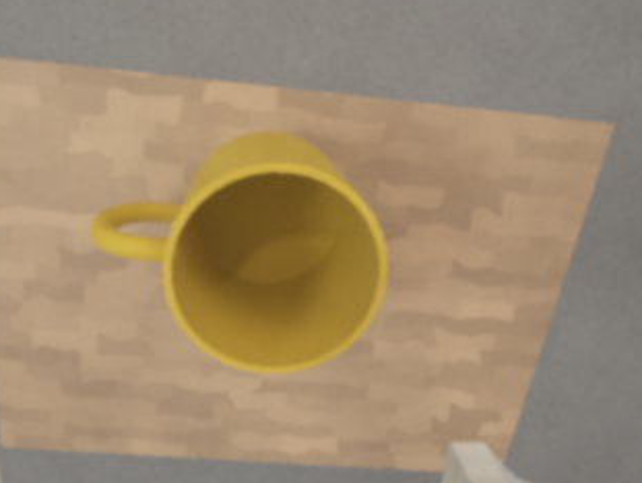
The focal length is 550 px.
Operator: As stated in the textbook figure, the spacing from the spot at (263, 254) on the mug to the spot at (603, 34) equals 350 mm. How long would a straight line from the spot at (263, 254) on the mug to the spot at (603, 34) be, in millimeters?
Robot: 350 mm
